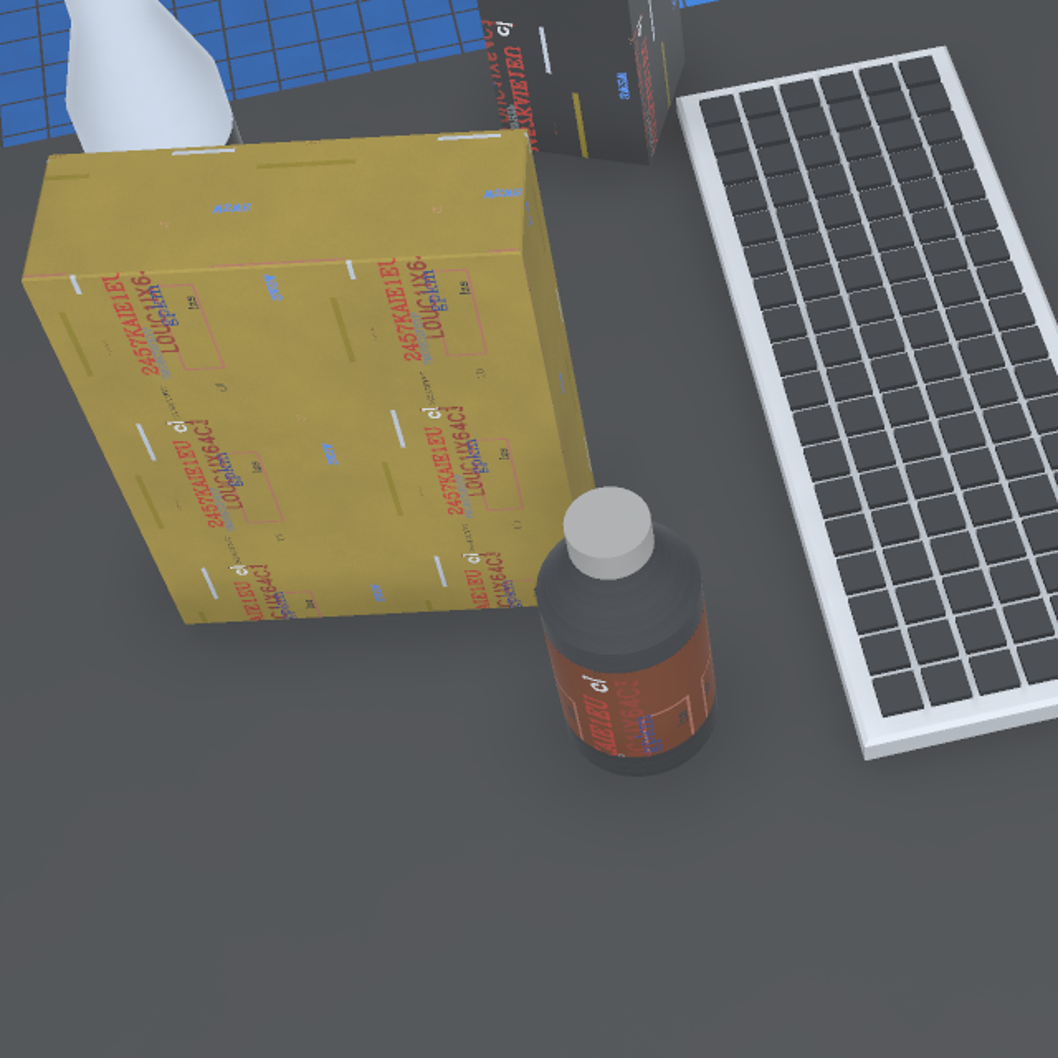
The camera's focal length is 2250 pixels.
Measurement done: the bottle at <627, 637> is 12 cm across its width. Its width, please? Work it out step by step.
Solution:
Actual size = 12.0 cm (as stated)
So the width is 12.0 cm.
